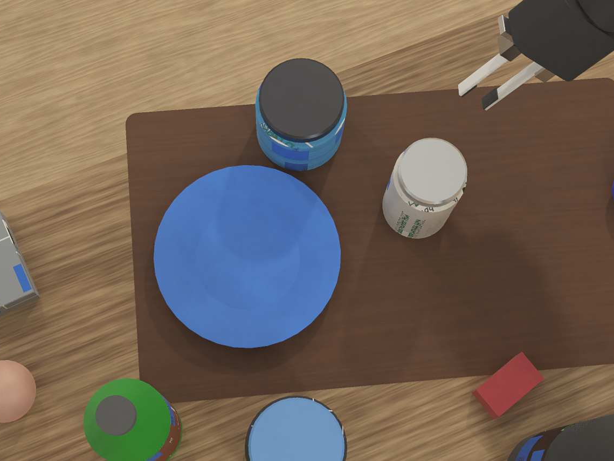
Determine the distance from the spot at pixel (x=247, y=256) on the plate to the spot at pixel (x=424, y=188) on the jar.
Roughly 8 inches.
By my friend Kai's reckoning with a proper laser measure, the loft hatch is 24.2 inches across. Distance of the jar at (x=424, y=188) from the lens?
Roughly 38.7 inches.
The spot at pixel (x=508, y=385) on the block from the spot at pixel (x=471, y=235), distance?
Roughly 6.1 inches.
